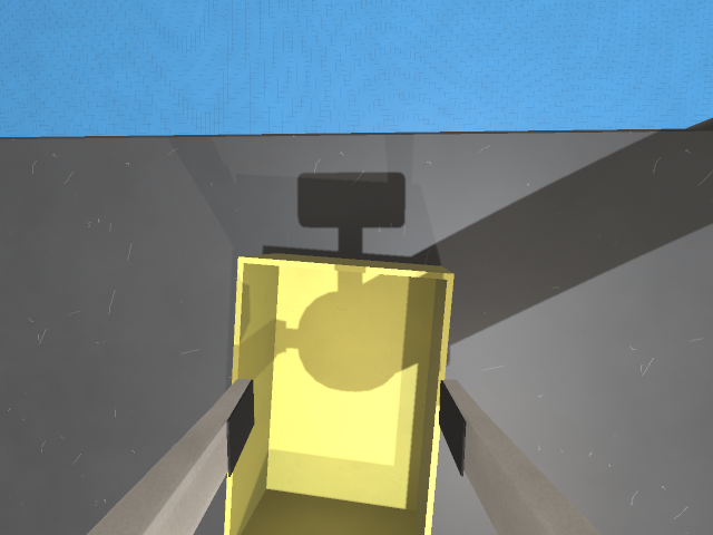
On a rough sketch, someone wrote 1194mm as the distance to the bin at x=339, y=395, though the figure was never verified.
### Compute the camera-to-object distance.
253mm.

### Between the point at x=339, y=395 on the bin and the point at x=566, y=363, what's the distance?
139mm.

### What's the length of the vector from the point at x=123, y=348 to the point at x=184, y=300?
56mm.

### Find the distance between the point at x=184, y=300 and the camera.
265mm.

